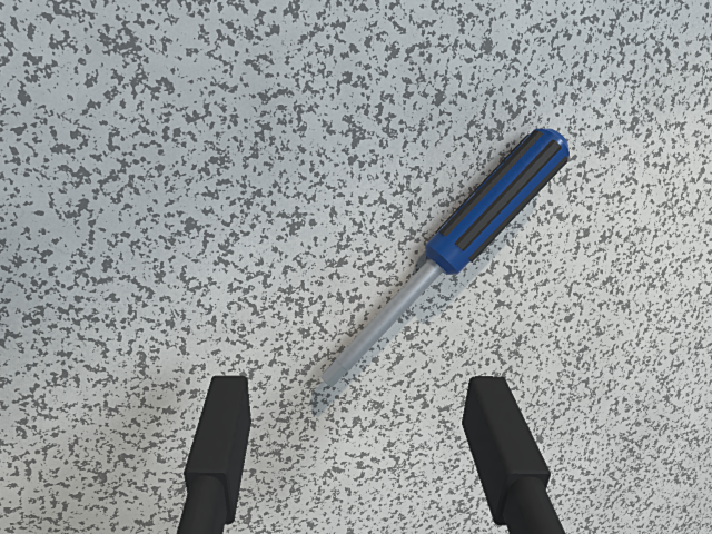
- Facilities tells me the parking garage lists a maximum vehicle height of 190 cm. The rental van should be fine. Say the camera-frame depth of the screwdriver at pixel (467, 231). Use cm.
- 19.9 cm.
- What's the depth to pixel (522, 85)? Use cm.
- 20.7 cm.
